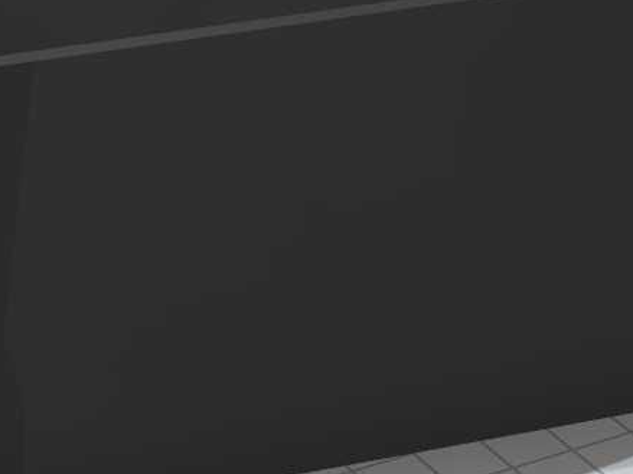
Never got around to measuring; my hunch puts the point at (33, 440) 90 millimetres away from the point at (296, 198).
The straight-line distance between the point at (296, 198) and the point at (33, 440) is 119 millimetres.
